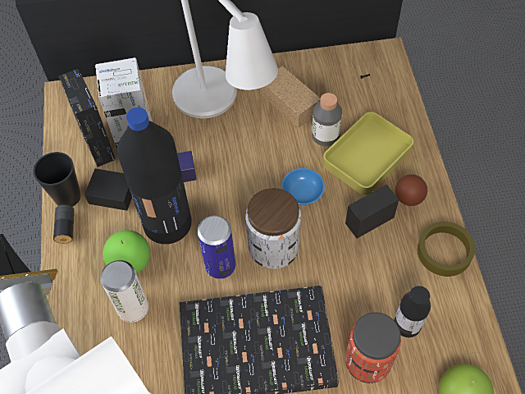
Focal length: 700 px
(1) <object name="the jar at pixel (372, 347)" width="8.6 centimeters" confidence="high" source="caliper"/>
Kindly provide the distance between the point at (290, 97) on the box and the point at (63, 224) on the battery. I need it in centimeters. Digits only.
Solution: 58.4
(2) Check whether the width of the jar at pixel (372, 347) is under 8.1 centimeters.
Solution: no
